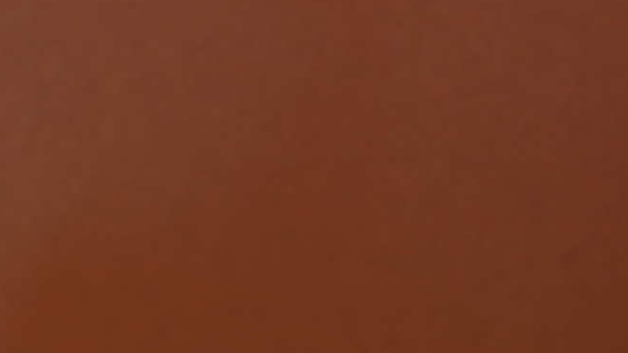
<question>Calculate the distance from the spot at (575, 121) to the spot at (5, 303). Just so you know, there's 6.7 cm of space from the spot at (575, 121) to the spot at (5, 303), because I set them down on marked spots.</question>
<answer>6.7 cm</answer>
